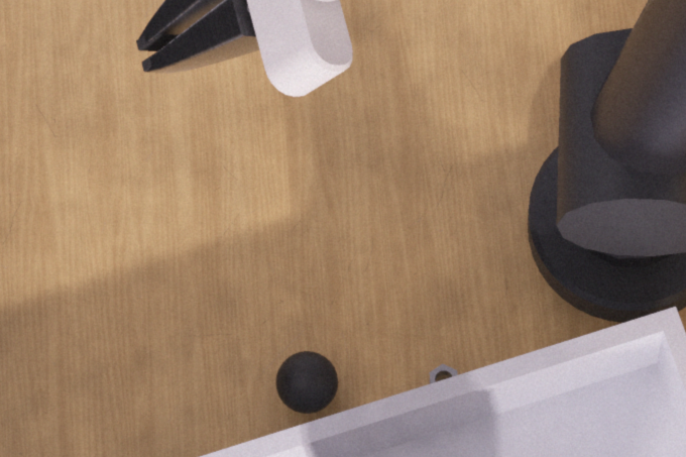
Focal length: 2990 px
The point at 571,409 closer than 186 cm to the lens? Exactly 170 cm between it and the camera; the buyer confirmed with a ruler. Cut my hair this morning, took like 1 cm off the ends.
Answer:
yes
